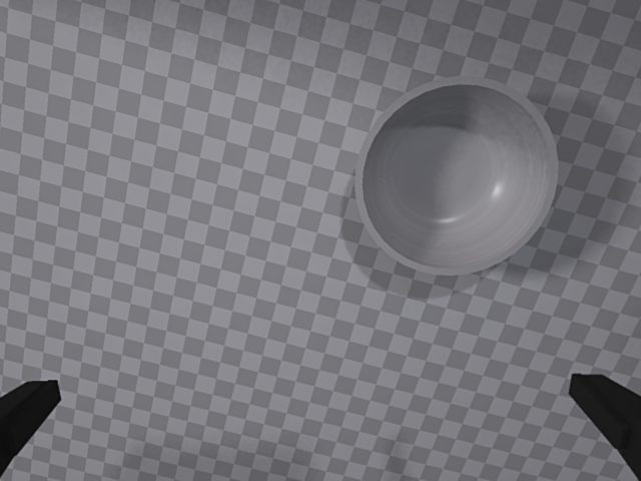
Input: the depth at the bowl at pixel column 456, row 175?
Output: Roughly 8.3 inches from the viewpoint.
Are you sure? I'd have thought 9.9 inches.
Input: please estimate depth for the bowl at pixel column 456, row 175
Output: Roughly 8.3 inches.
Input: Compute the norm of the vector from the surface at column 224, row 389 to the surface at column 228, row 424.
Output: 0.9 inches
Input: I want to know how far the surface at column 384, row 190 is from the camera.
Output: Somewhere near 8.2 inches.
